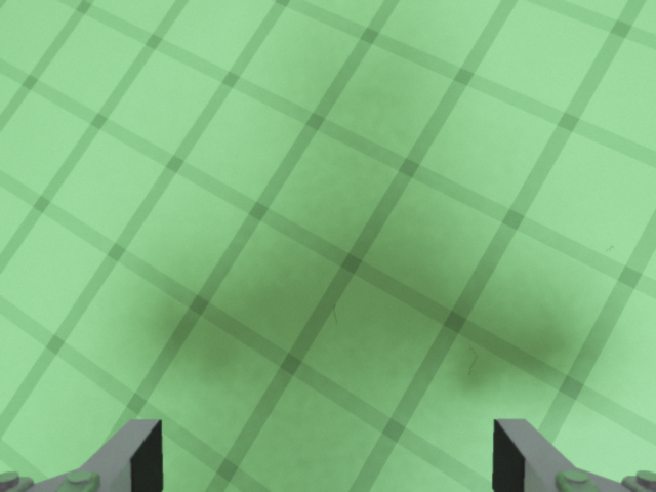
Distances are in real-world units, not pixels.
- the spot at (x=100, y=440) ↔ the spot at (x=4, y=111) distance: 164 mm
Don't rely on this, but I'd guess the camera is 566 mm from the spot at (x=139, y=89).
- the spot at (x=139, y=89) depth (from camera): 268 mm
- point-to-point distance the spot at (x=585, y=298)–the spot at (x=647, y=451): 54 mm
